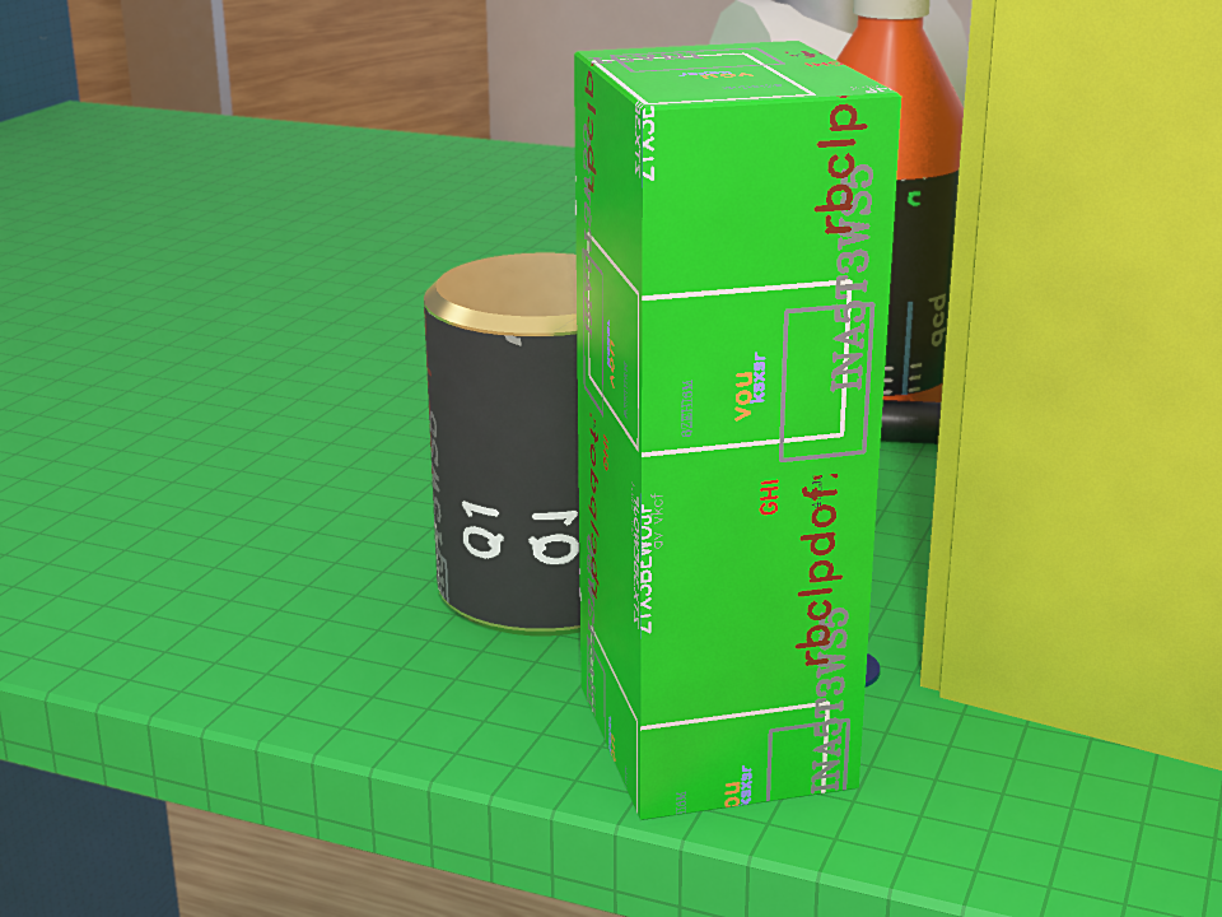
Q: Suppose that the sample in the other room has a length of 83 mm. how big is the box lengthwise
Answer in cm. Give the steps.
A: Distance ≈ 47.8 cm
Edges: (736, 44), (745, 804)
Span in pixels = √((745 - 736)² + (804 - 44)²) = 760 px
Focal length ≈ 1770 px
Real span = distance · span in pixels / focal length = 47.8 · 760 / 1770 = 20.5 cm
